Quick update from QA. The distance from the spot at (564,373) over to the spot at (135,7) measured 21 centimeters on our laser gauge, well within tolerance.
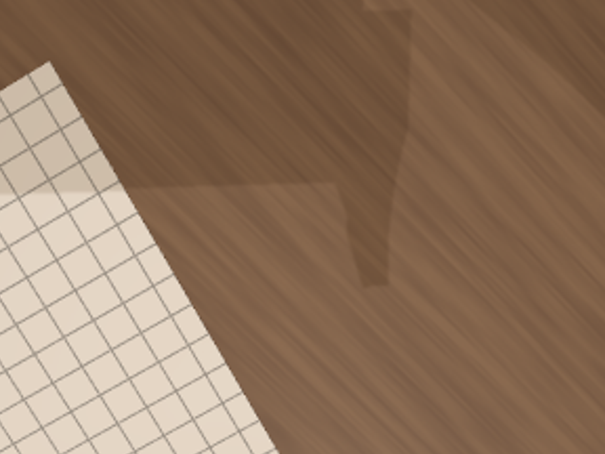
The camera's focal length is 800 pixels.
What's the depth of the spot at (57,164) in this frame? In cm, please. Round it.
29 centimeters
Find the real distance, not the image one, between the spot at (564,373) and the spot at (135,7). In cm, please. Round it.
21 centimeters
